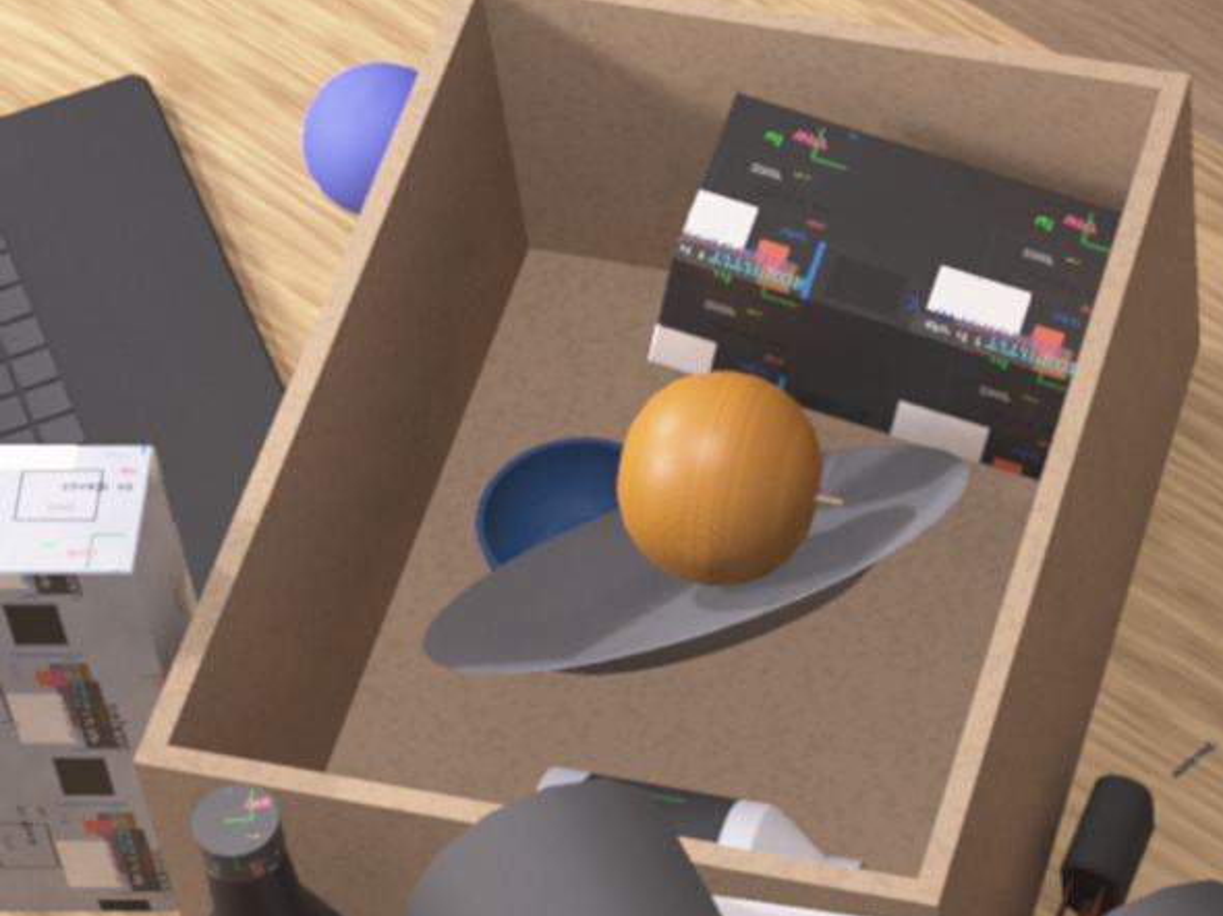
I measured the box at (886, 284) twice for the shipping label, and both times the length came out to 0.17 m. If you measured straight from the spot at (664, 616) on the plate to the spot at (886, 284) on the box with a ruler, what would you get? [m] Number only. 0.17
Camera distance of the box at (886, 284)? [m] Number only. 2.34
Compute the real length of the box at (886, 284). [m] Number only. 0.17
